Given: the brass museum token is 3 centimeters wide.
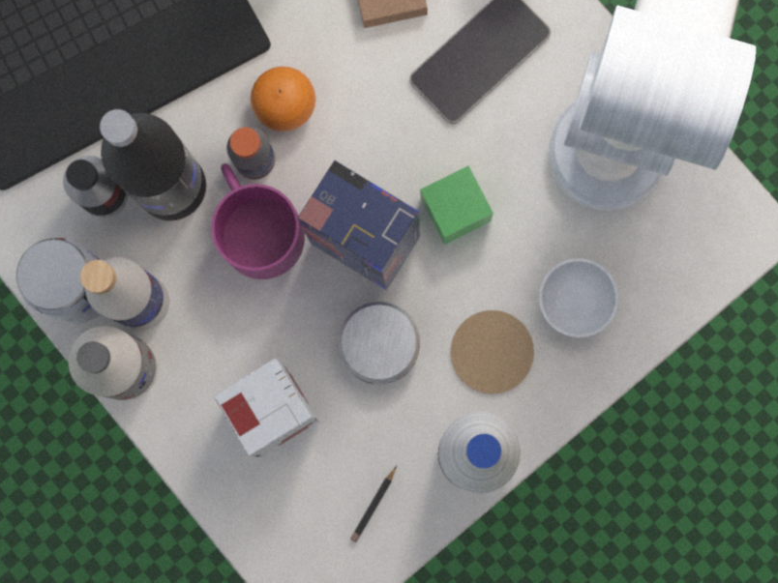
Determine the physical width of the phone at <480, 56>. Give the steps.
Depth ~ 171.9 cm
Endpoints: (457, 31), (503, 80)
Apparent size = sqrt((503 - 457)**2 + (80 - 31)**2) = 67 px
Focal length ~ 1590 px
Actual size = depth * apparent size / focal length = 171.9 * 67 / 1590 = 7.2 cm
